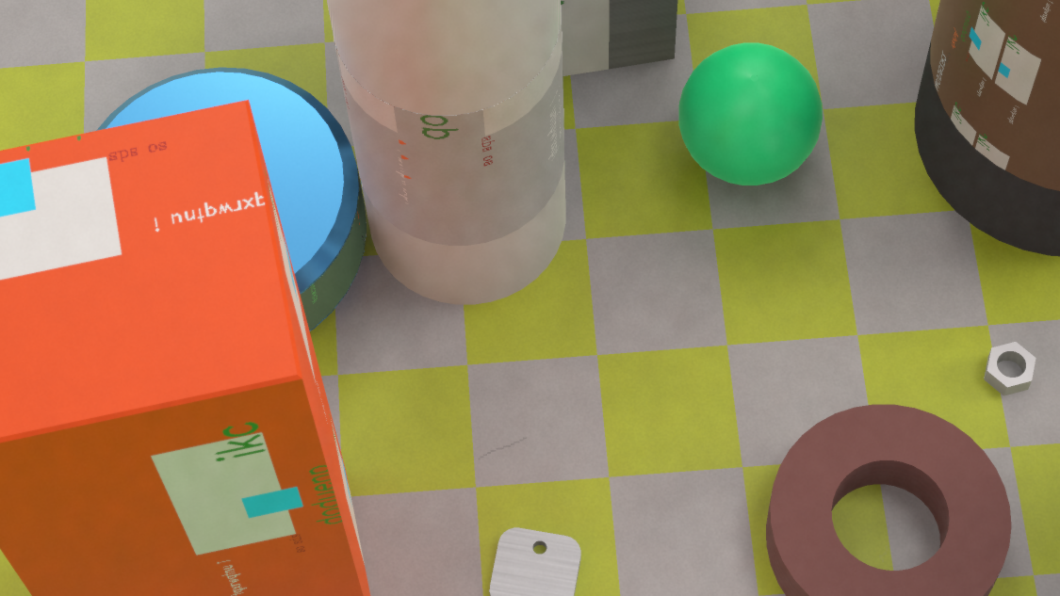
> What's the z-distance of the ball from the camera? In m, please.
0.683
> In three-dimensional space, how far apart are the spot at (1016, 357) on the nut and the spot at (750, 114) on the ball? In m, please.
0.104
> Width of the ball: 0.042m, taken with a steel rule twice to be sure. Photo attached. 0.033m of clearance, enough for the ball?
no
